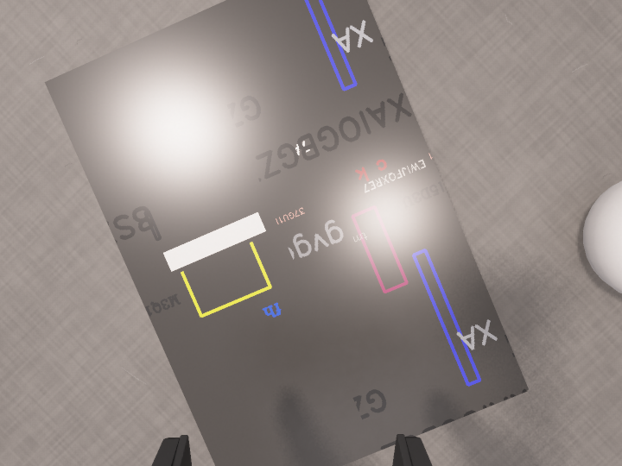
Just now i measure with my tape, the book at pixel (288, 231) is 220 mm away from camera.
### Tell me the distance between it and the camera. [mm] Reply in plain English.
It's 220 mm, as stated.

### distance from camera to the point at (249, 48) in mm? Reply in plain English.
Depth: 216 mm.

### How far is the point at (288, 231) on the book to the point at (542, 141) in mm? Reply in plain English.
I get 135 mm.

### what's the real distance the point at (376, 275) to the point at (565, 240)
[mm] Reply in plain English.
Straight line: 101 mm.

